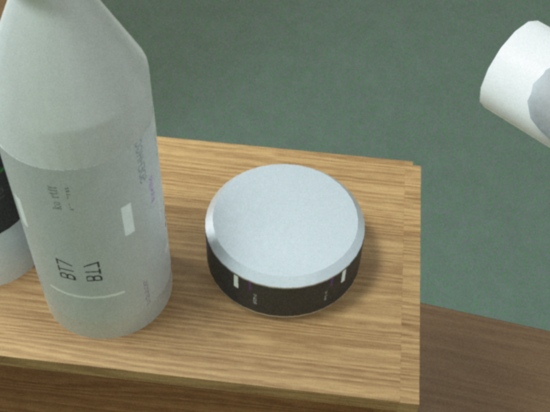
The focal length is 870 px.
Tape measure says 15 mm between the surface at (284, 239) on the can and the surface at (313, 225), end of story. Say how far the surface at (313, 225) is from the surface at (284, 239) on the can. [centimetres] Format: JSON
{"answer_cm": 1.5}
